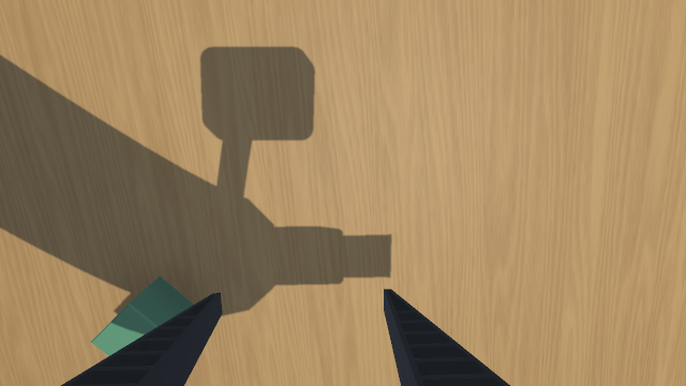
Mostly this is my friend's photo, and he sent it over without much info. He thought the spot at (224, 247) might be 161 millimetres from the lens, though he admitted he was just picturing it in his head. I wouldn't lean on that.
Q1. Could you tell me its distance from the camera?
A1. 210 millimetres

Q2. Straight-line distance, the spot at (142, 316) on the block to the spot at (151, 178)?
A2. 77 millimetres

